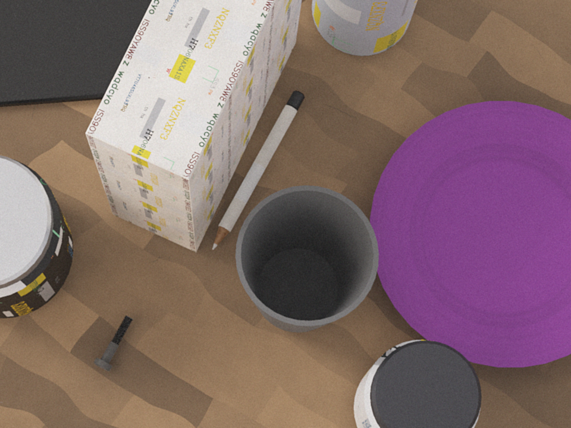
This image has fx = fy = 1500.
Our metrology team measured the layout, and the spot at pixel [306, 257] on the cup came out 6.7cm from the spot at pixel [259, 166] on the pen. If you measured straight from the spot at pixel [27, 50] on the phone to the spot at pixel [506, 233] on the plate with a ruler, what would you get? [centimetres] 33.5
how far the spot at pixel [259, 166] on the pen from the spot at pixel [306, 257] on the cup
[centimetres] 6.7
